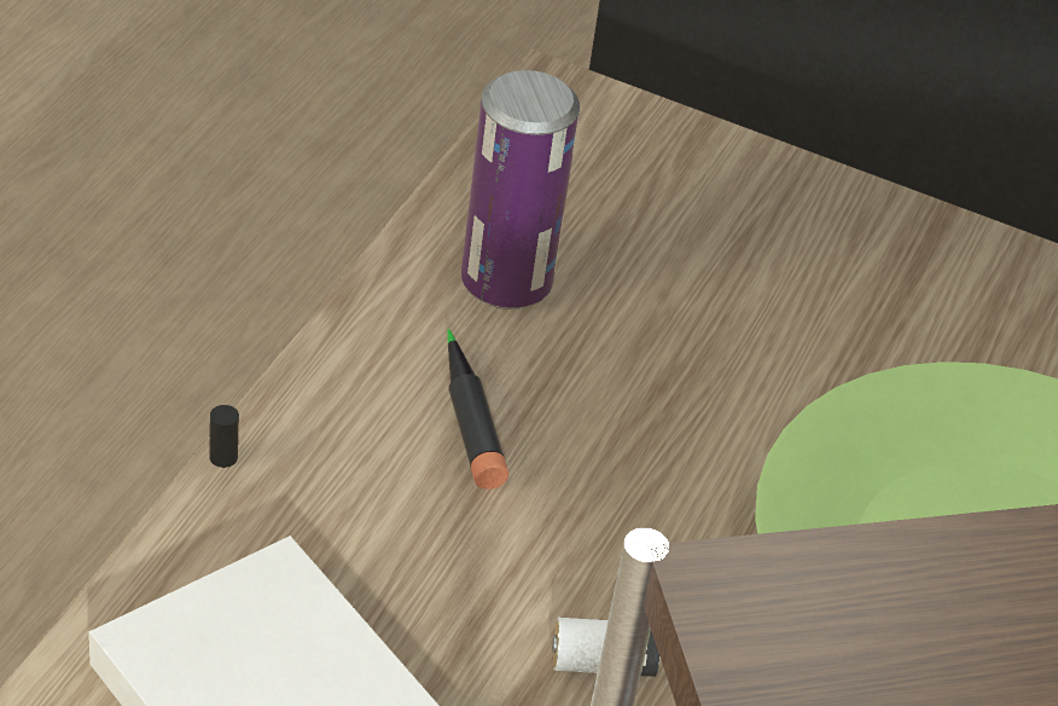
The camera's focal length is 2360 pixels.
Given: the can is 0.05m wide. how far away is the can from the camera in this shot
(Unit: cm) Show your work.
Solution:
Real size ≈ 5.0 cm (given)
Endpoints: (471, 183), (565, 195)
Size in pixels = √((565 - 471)² + (195 - 183)²) = 95 px
Distance from the camera = focal length × real size / size in pixels = 2360 × 5.0 / 95 = 124.2 cm
